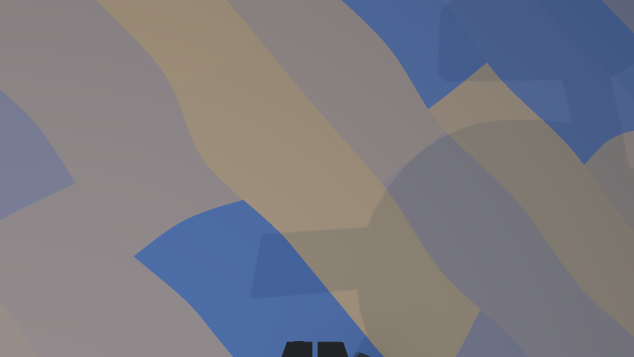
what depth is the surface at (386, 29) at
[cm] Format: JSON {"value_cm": 25}
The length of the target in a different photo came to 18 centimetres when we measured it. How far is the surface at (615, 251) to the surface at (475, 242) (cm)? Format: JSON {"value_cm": 7.3}
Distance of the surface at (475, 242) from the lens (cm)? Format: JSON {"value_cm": 22.5}
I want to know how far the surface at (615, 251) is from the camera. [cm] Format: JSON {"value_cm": 24.2}
